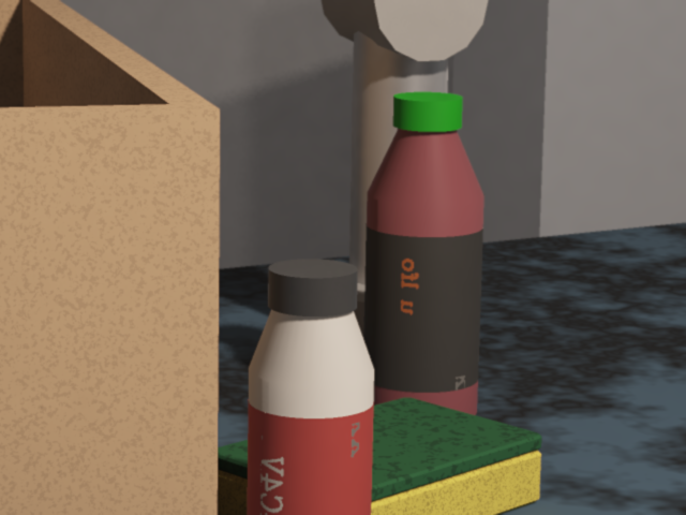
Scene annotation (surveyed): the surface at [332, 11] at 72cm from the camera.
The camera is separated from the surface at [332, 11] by 72cm.
